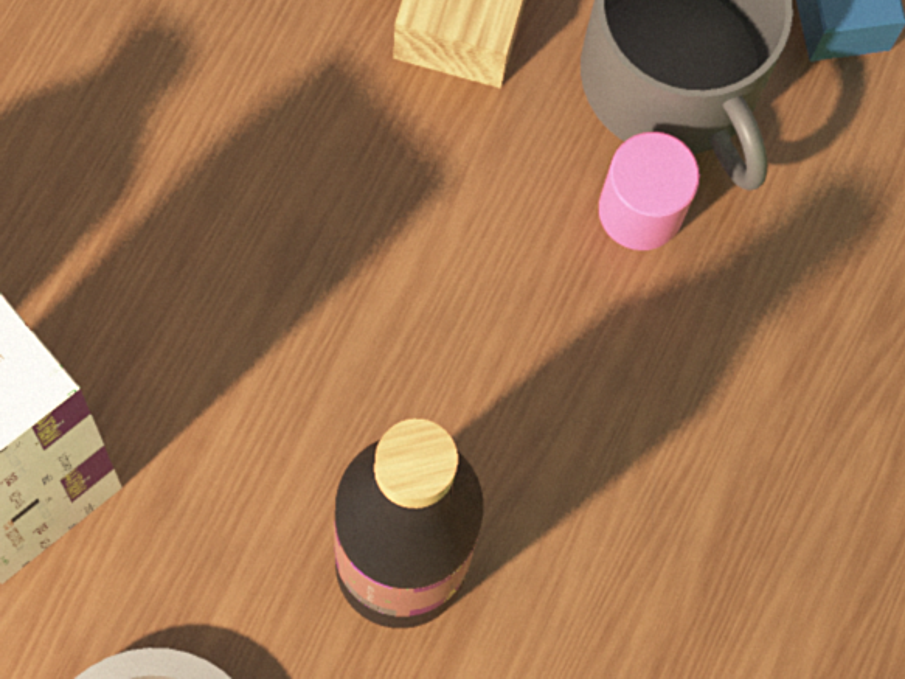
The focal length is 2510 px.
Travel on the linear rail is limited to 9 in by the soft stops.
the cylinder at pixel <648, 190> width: 1.6 in.
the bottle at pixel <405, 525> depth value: 38.1 in.
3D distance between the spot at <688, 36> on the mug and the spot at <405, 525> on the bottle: 14 in.
